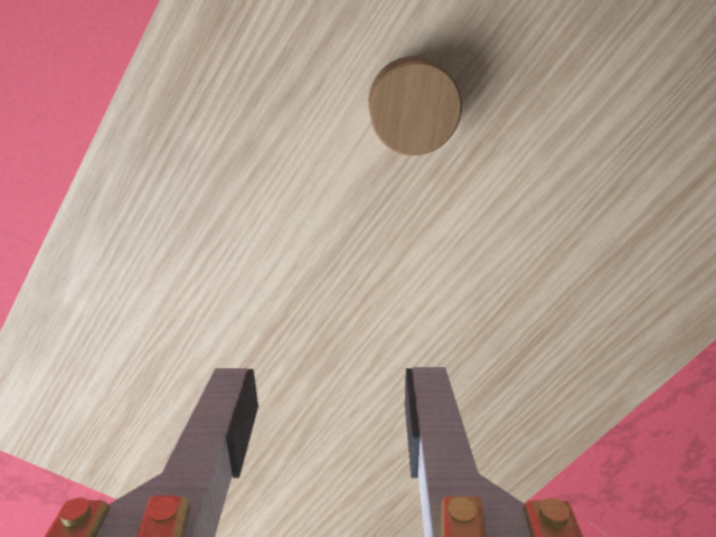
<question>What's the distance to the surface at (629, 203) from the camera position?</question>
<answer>26.1 centimetres from the camera.</answer>
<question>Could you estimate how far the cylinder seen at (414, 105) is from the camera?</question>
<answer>It's roughly 21.6 centimetres from the lens.</answer>
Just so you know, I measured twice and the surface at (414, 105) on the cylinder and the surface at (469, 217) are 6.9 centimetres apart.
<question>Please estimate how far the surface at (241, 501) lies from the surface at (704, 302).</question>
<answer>Straight line: 29.5 centimetres.</answer>
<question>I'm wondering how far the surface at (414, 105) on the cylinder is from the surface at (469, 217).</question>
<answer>According to the information above, 6.9 centimetres.</answer>
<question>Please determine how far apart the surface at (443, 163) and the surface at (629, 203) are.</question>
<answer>I get 9.3 centimetres.</answer>
